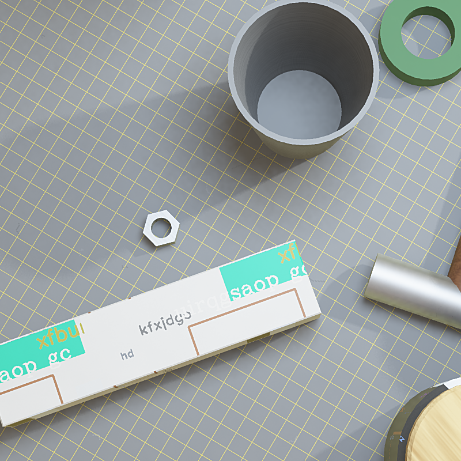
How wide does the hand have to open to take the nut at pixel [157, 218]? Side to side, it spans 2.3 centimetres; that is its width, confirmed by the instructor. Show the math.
Actual size = 2.3 cm (given)
So the width is 2.3 cm.
